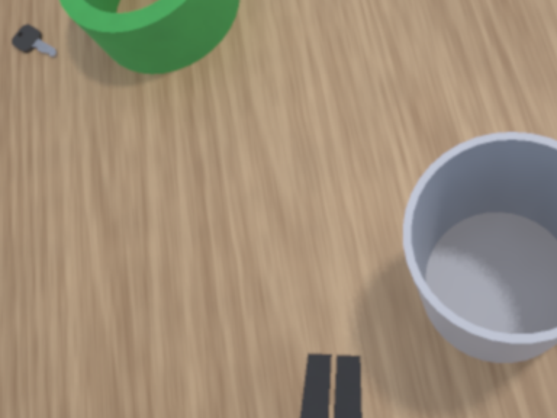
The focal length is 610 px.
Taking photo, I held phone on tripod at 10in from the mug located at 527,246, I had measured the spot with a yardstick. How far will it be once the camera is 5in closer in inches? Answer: 5in
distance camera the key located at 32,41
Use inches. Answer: 14in
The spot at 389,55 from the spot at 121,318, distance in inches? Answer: 7in
